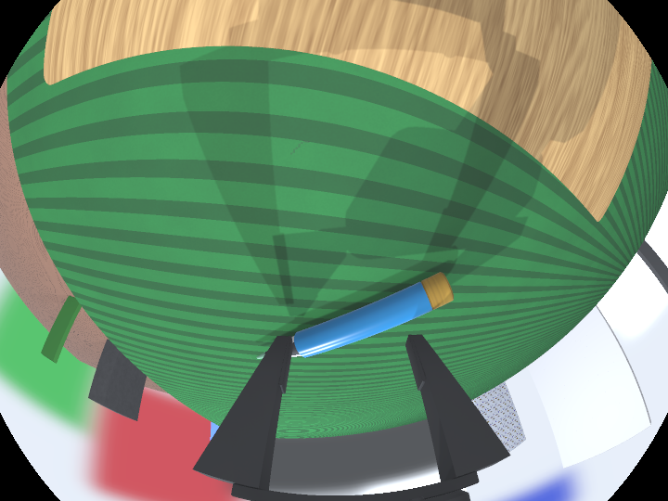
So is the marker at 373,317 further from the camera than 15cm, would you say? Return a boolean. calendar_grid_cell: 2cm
False
